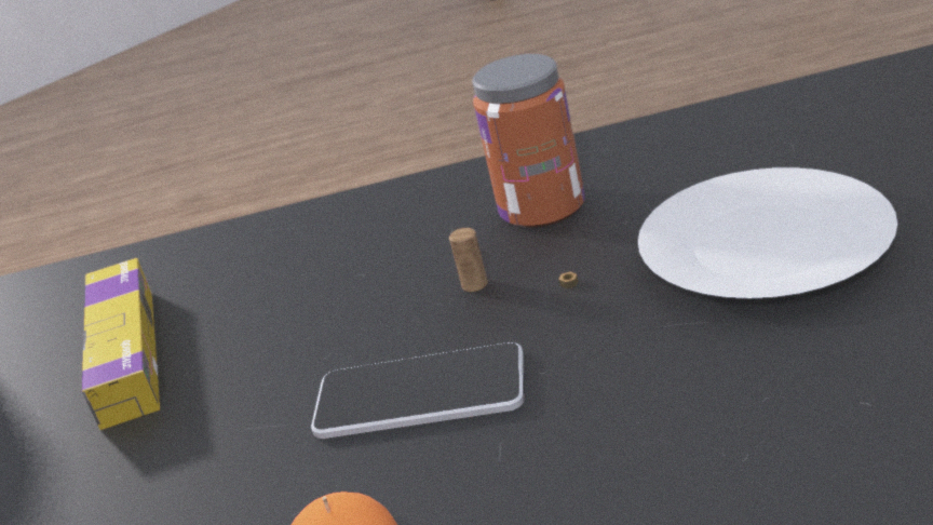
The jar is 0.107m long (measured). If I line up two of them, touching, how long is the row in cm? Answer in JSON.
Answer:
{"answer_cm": 21.4}
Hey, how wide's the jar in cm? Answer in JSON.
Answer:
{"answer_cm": 5.5}
